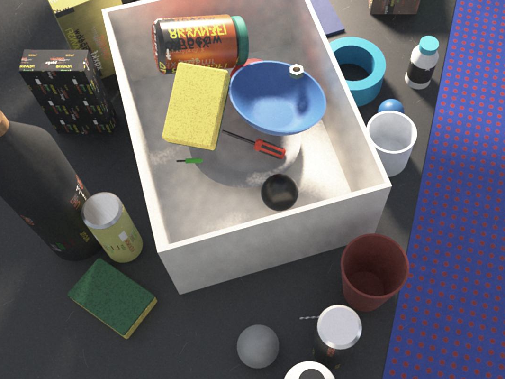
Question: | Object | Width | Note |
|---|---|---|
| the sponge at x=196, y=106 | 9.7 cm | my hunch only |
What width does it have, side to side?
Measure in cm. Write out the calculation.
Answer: Depth ≈ 81.7 cm
Edge pixels: (170, 100), (223, 112)
Span in the image = √((223 − 170)² + (112 − 100)²) = 54 px
Focal length ≈ 590 px
True span = depth × span in the image / focal length = 81.7 × 54 / 590 = 7.5 cm
